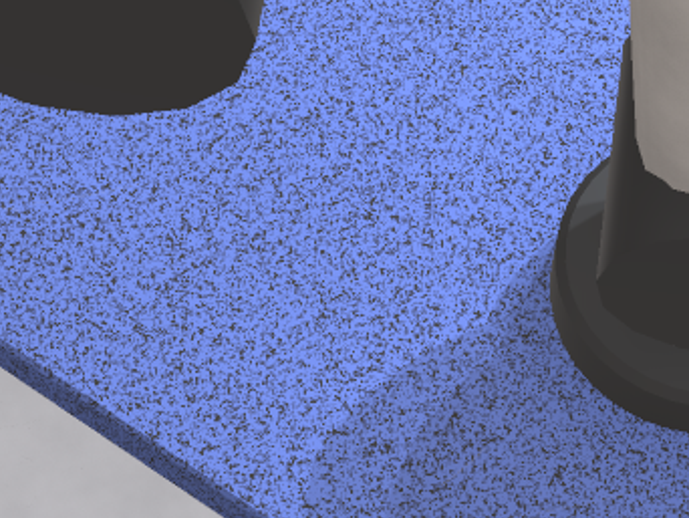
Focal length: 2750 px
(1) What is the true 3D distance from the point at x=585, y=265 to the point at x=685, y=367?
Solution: about 0.059 meters
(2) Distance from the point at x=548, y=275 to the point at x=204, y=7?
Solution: about 0.511 meters
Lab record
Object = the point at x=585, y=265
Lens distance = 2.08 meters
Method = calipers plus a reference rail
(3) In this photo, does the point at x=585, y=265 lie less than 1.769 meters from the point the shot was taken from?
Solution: no
